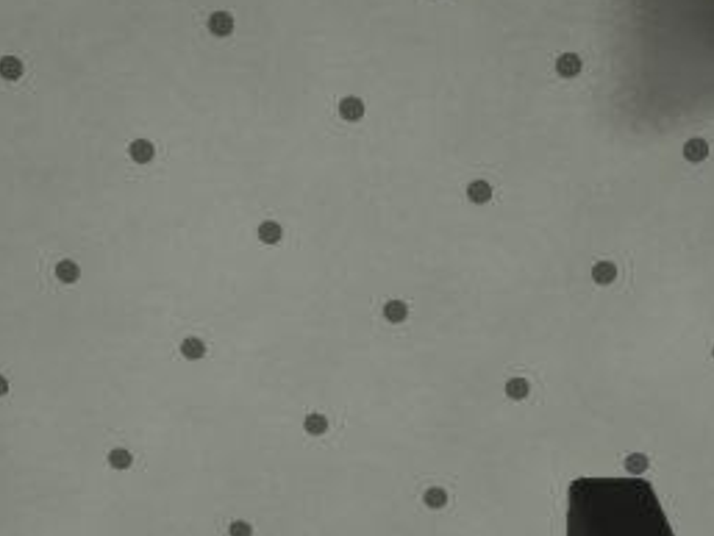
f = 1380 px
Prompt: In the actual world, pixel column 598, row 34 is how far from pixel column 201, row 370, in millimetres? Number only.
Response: 73

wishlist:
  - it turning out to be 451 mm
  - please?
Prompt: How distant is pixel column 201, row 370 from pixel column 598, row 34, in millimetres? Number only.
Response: 73

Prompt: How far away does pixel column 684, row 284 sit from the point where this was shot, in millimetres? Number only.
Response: 192

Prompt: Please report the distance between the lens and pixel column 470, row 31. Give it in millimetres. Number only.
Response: 182

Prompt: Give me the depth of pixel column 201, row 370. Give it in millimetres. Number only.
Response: 199

